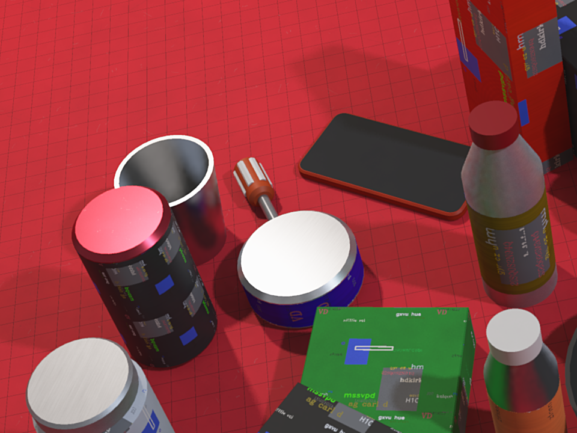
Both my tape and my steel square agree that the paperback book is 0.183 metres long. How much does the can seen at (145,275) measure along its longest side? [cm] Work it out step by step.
Depth ~ 93.1 cm
Edges: (105, 192), (189, 361)
Apparent span = sqrt((189 - 105)**2 + (361 - 192)**2) = 189 px
Focal length ~ 1390 px
Actual span = depth * apparent span / focal length = 93.1 * 189 / 1390 = 12.7 cm
